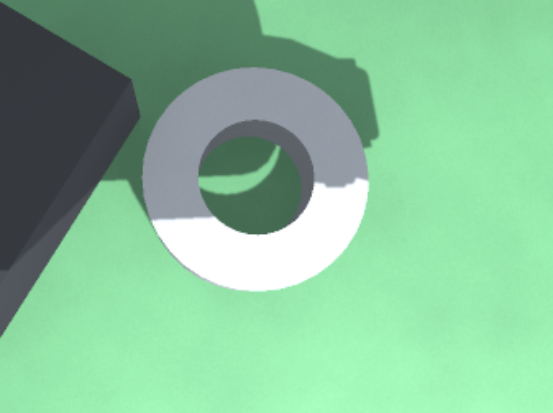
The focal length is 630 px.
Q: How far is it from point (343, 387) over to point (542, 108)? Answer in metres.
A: About 0.108 metres
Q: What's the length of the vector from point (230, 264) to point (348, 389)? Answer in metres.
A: About 0.054 metres
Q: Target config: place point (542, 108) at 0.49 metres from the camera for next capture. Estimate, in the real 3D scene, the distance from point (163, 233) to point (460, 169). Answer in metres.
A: About 0.096 metres
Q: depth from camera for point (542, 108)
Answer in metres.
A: About 0.209 metres
